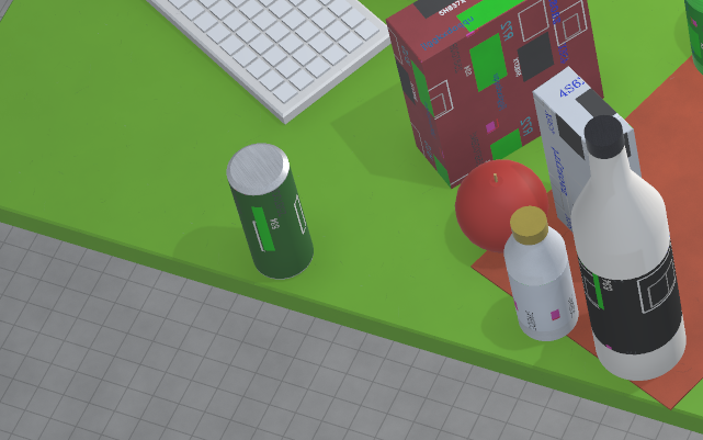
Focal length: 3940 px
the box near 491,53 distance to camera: 3.3 metres
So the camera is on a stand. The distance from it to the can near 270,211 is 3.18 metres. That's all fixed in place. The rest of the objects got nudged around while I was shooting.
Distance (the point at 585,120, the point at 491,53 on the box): 0.14 metres
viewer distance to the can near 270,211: 3.18 metres
